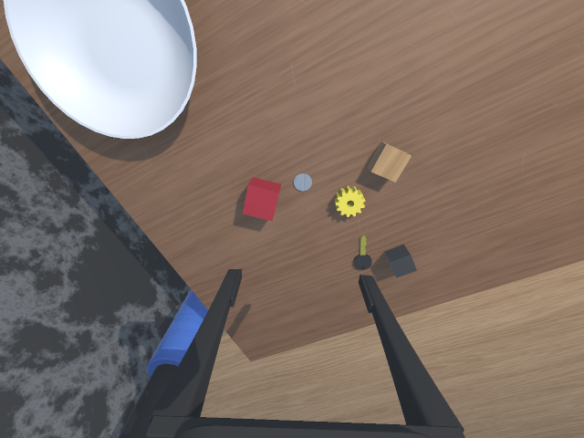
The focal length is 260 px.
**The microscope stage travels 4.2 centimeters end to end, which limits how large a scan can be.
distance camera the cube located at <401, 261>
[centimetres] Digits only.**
34.4

